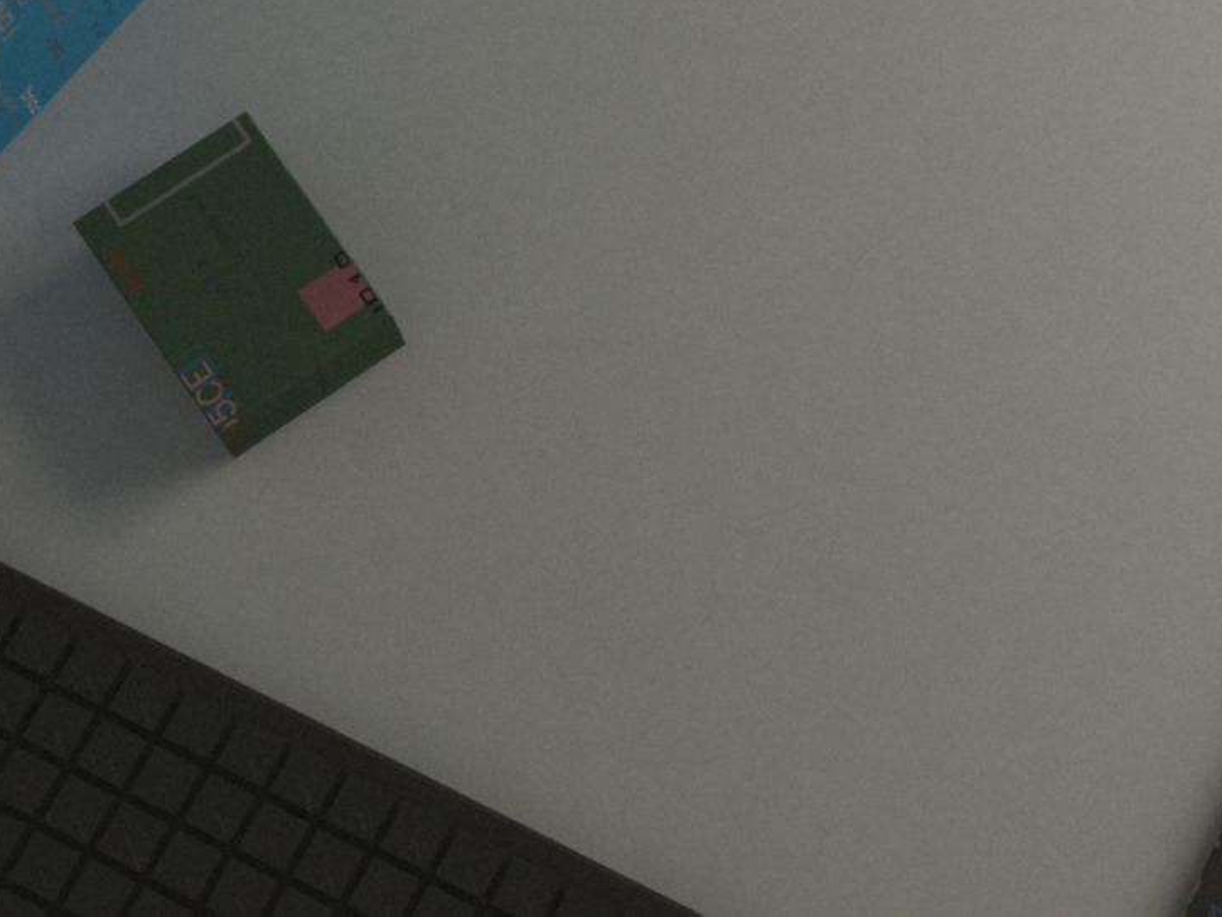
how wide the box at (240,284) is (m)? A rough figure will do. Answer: 0.06 m.
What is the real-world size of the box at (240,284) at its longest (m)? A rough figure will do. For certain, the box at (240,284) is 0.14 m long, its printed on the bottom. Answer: 0.14 m.
